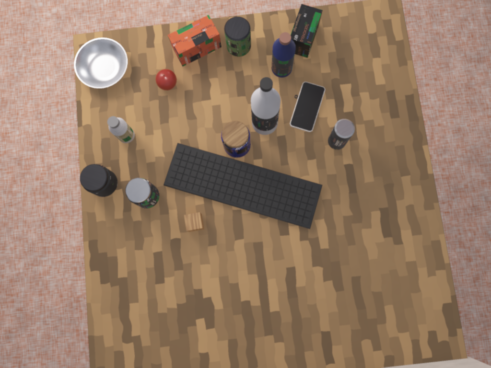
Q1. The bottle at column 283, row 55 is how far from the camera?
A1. Looks like 129 cm.

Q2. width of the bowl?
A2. Around 16 cm across.

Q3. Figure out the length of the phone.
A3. It measures roughly 14 cm.

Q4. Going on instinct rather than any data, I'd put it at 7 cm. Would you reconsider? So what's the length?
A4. around 14 cm

